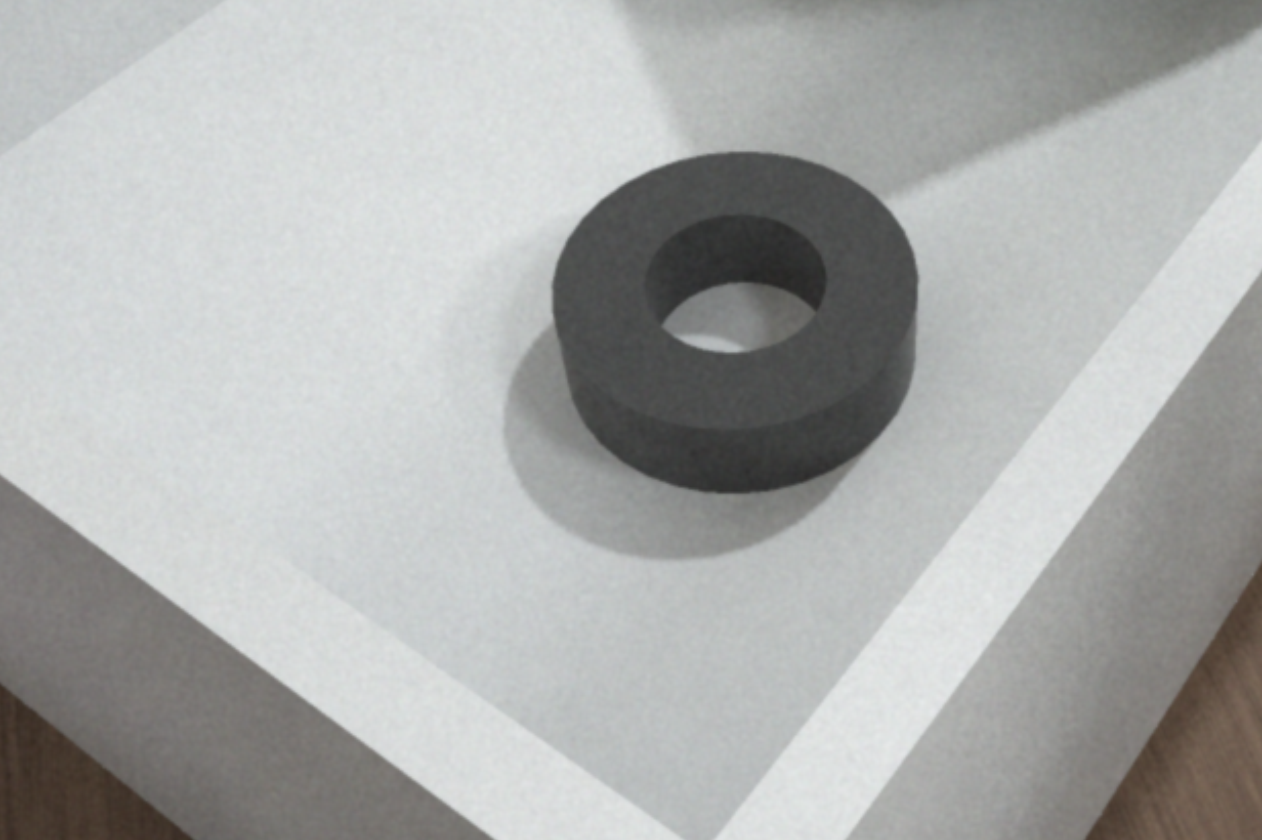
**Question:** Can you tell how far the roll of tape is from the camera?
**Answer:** 28.5 centimetres

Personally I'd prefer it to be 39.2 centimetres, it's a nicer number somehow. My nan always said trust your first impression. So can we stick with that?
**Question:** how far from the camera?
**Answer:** 28.5 centimetres

